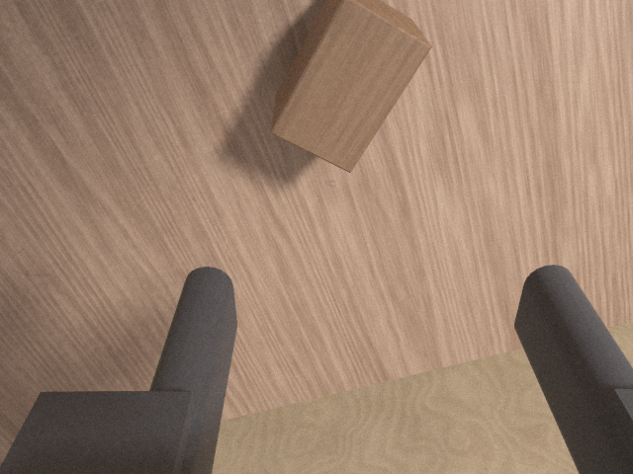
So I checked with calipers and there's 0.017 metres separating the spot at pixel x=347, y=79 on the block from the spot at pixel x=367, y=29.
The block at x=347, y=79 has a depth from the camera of 0.185 metres.
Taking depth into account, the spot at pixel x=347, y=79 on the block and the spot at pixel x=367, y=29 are 0.017 metres apart.
